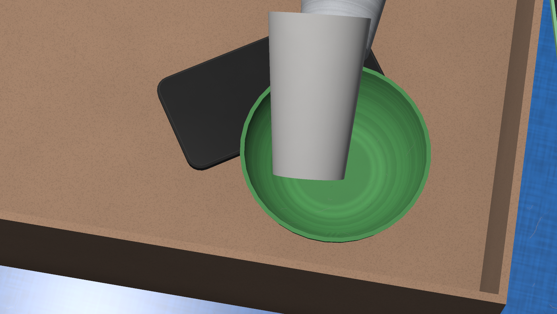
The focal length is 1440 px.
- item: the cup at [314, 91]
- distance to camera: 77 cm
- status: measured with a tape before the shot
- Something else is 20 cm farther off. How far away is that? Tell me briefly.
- That comes to 97 cm.
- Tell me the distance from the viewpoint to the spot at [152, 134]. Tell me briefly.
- The depth is 85.2 cm.
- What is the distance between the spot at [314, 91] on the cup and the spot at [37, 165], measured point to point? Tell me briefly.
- 18.1 cm
